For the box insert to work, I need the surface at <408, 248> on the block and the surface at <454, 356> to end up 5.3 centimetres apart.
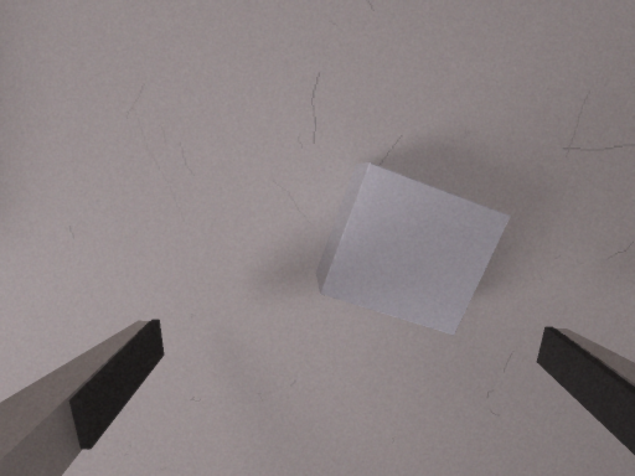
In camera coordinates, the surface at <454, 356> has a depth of 11.9 centimetres.
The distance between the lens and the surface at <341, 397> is 11.9 centimetres.
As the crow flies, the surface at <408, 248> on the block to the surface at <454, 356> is 6 centimetres.
